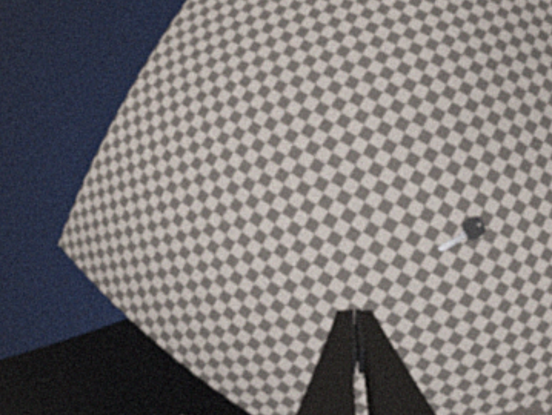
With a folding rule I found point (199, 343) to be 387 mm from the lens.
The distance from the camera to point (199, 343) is 387 mm.
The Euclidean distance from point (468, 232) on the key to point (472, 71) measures 156 mm.
